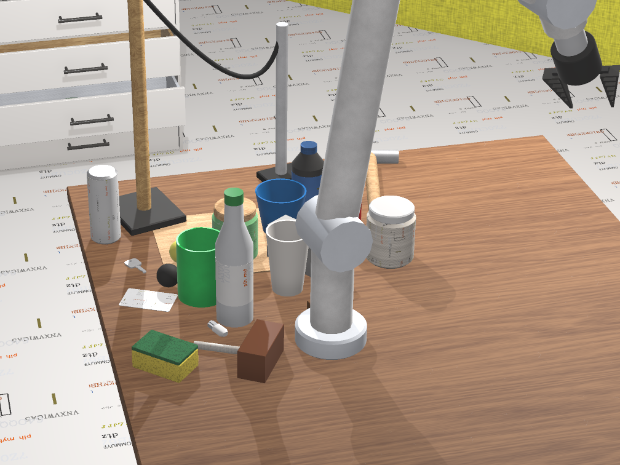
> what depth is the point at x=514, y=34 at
Its depth is about 5.41 m.
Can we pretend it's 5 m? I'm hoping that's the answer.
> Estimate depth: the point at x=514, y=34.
Around 5.41 m.
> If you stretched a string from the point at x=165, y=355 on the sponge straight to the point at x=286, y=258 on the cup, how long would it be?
I'd say 0.29 m.
